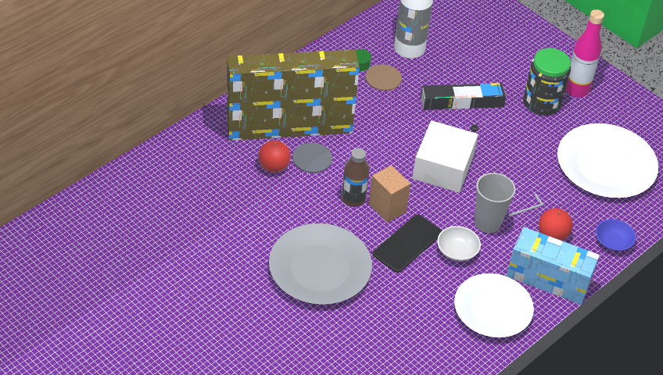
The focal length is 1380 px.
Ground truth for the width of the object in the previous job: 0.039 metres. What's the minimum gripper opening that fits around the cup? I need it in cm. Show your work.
Distance ≈ 286.1 cm
Opposite edges: (475, 201), (509, 203)
Apparent size = √((509 - 475)² + (203 - 201)²) = 34 px
Real size = distance · apparent size / focal length = 286.1 · 34 / 1380 = 7.0 cm
